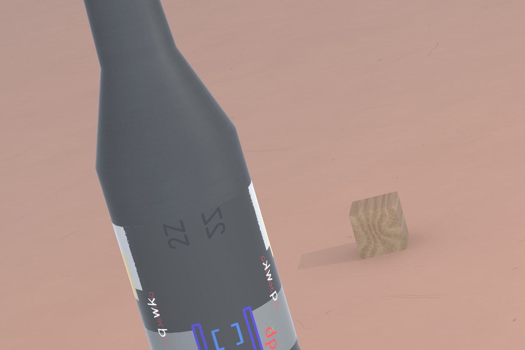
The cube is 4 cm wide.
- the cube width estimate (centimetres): 4
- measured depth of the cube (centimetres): 152
